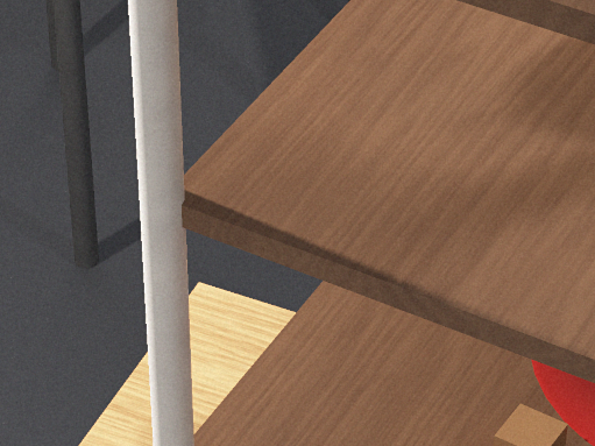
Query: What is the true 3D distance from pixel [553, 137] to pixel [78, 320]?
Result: 66.1in.
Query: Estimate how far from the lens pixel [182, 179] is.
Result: 35.1in.
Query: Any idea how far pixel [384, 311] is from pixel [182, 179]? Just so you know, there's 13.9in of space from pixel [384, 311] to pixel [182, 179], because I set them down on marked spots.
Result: 13.9in.
